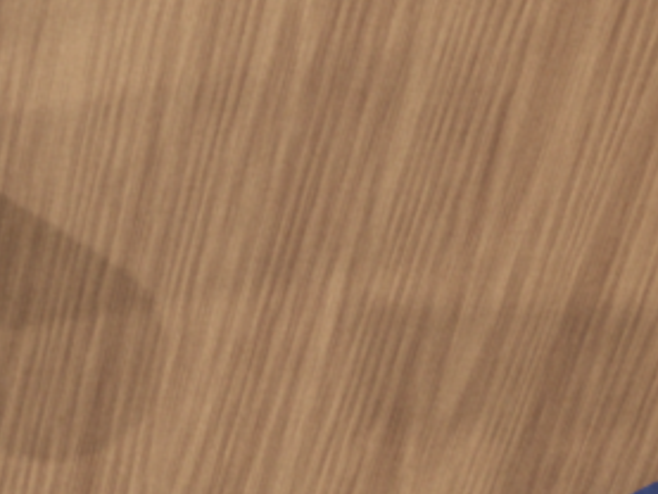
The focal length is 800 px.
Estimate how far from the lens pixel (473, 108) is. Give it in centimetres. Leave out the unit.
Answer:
30.4
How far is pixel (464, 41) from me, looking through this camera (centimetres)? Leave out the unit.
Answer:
29.8
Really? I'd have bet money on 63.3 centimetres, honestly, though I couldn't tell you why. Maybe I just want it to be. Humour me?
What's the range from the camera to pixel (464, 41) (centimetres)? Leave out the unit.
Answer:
29.8
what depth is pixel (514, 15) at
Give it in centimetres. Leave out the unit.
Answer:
30.4
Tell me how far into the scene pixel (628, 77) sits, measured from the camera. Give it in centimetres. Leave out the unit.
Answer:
32.5
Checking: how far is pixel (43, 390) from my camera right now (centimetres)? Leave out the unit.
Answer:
26.3
